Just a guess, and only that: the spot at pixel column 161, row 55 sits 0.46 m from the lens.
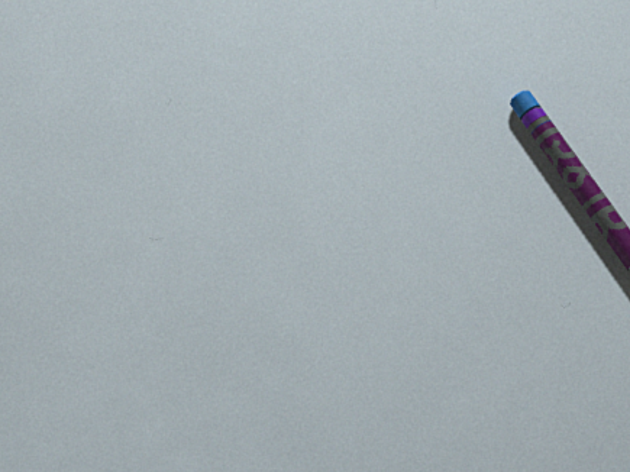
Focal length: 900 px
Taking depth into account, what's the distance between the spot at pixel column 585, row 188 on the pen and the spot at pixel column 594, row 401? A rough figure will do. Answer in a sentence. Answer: The direct distance between the spot at pixel column 585, row 188 on the pen and the spot at pixel column 594, row 401 works out to 0.08 m.
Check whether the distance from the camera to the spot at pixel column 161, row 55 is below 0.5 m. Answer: yes
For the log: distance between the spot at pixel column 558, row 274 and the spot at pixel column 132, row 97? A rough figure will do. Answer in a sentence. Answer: The direct distance between the spot at pixel column 558, row 274 and the spot at pixel column 132, row 97 works out to 0.18 m.
